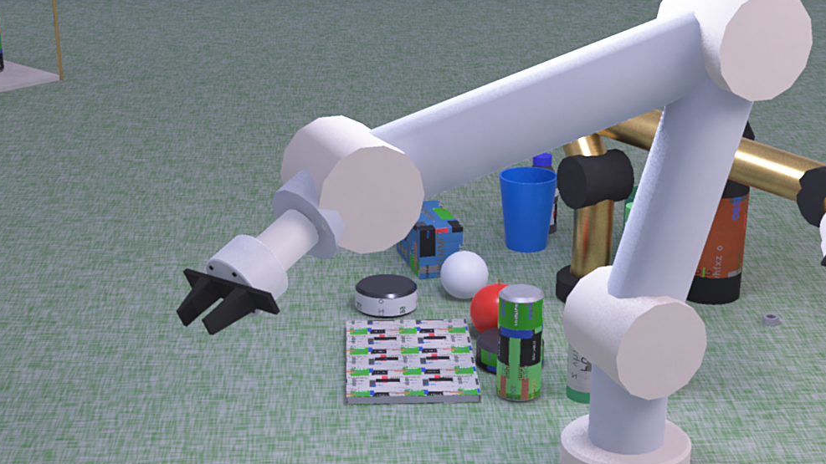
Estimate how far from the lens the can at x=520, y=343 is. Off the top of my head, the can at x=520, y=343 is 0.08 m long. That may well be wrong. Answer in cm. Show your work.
True size: about 14.0 cm
Endpoints: (518, 401), (521, 284)
Size in the image = sqrt((521 - 518)^2 + (401 - 284)^2) = 117 px
Focal length: about 1480 px
Distance = focal length * true size / size in the image = 1480 * 14.0 / 117 = 177.1 cm
